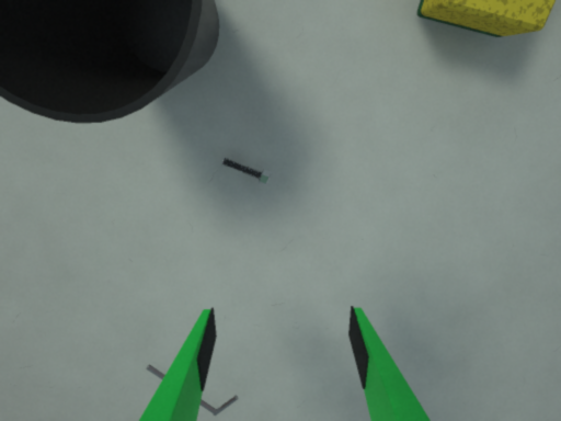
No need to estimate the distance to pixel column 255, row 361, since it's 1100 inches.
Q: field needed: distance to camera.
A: Roughly 12 inches. The 1100 inches figure must have the wrong number or unit.
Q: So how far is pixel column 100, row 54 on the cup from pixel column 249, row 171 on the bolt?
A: 4.2 inches
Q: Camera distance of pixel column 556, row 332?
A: 11.6 inches
